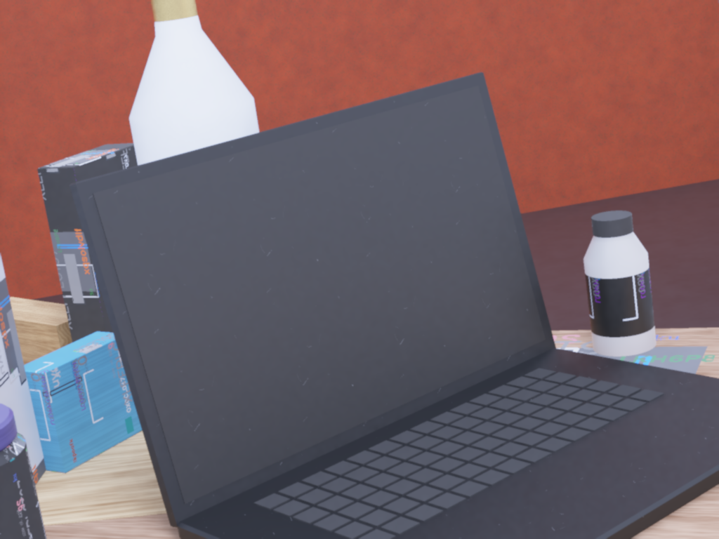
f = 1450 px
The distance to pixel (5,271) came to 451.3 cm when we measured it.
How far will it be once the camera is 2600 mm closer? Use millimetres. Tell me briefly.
Going by the figure you gave, it's 1913 mm.
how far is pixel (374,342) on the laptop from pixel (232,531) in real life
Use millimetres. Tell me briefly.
188 mm
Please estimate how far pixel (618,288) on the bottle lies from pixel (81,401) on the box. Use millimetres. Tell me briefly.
I get 400 mm.
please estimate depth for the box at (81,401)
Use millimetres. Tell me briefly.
Depth: 1021 mm.
